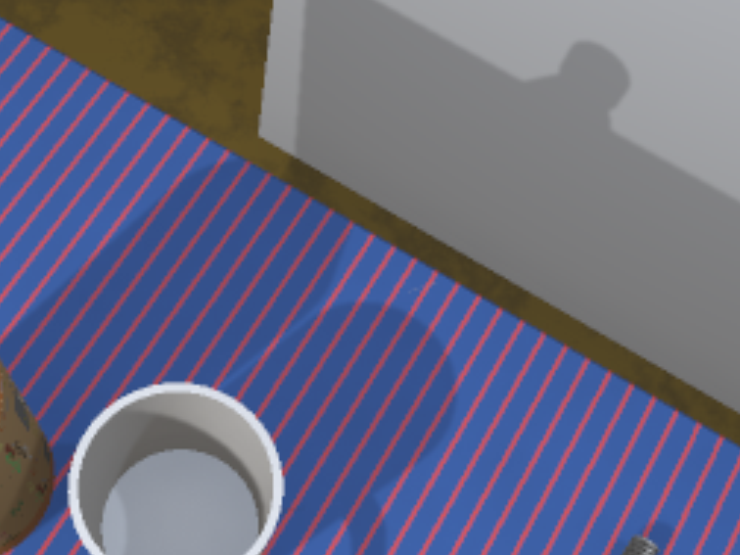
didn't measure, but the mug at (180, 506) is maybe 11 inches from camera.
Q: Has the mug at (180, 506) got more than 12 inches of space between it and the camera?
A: Yes.
